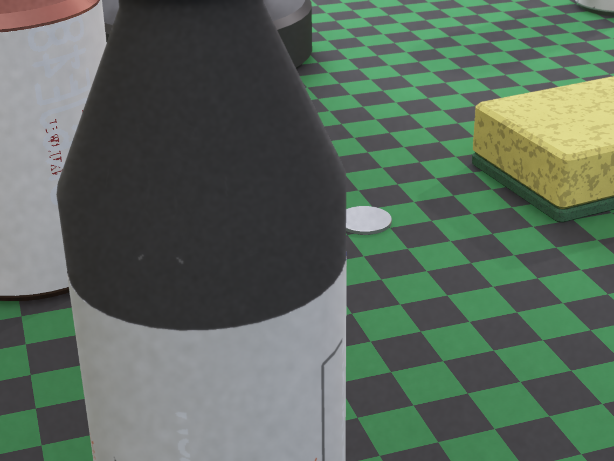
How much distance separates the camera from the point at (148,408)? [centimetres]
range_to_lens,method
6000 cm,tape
About 20 cm, going by the photo. Is 6000 cm a typo?
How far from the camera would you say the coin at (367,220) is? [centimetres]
About 44.6 cm.
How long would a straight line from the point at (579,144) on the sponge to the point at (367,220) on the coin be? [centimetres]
approx 9.5 cm
